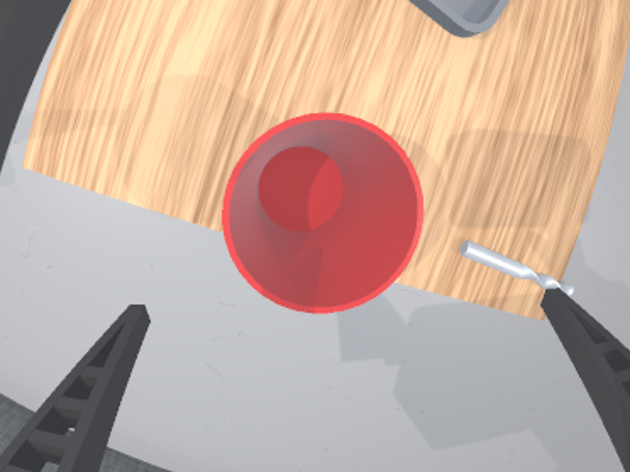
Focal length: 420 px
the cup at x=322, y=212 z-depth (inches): 10.7
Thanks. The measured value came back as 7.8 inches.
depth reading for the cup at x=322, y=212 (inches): 7.8
